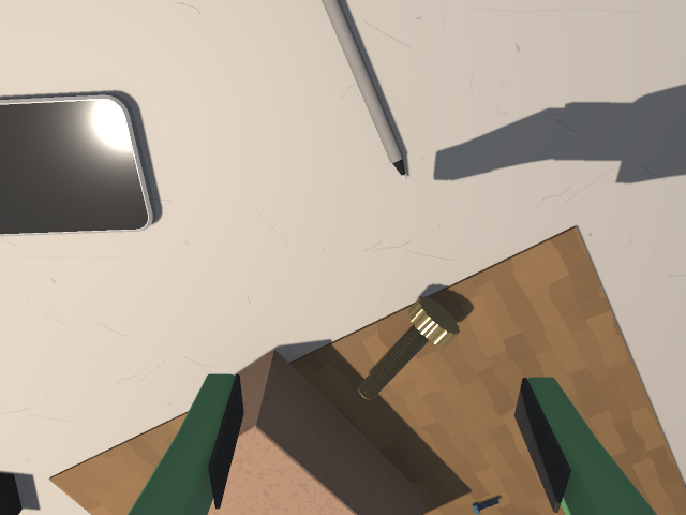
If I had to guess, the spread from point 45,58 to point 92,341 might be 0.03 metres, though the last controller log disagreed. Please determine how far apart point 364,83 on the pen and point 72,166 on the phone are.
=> 0.15 metres
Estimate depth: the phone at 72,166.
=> 0.25 metres
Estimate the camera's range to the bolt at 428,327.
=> 0.26 metres
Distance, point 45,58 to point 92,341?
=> 0.16 metres
